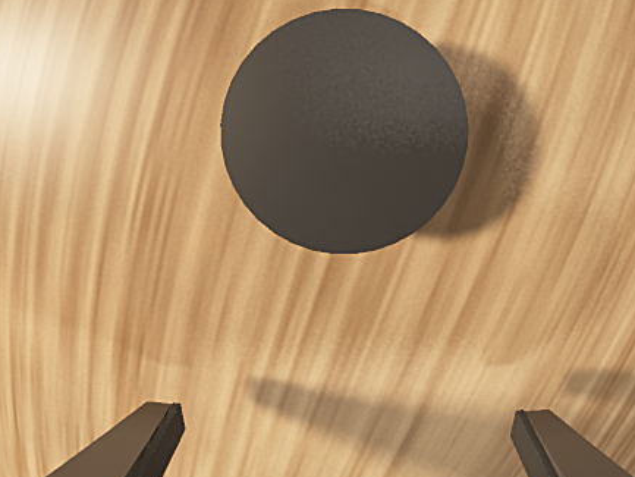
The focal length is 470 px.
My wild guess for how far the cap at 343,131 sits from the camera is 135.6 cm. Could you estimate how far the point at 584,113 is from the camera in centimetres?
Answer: around 9.9 cm
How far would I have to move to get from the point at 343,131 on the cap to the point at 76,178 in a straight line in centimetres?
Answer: around 7.1 cm
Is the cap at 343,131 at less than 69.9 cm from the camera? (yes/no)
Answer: yes
